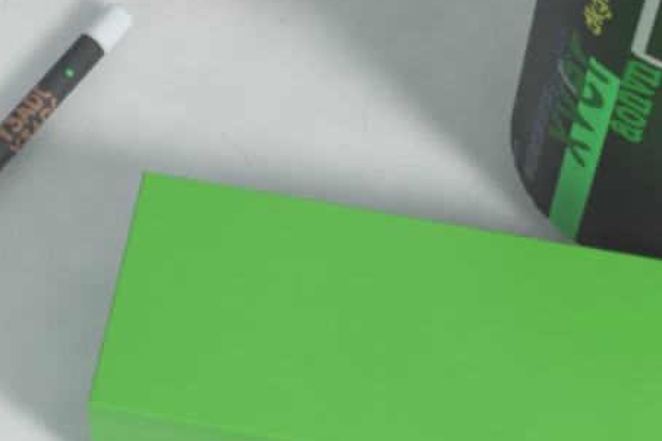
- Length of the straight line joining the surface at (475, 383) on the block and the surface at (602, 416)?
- 1in.
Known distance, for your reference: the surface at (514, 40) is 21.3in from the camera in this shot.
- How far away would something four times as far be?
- 85.2in.
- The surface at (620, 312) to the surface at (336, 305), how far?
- 2.2in.
